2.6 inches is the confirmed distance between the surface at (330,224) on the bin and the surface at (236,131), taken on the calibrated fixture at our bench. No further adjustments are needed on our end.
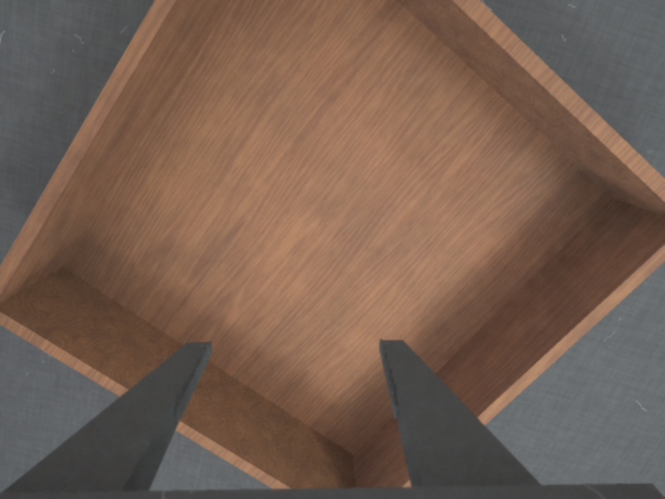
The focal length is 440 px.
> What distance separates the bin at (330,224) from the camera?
9 inches.
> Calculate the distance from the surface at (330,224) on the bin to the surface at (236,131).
2.6 inches.
